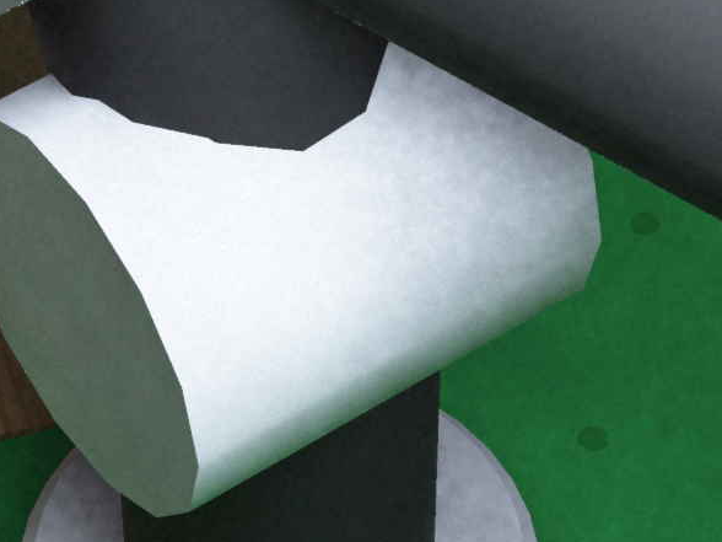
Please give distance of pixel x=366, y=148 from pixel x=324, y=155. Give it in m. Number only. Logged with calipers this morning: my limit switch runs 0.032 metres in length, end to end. 0.01
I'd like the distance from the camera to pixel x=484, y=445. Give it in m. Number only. 1.051
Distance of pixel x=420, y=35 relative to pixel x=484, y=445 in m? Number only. 0.245
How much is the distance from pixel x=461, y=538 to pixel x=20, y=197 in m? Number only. 0.193
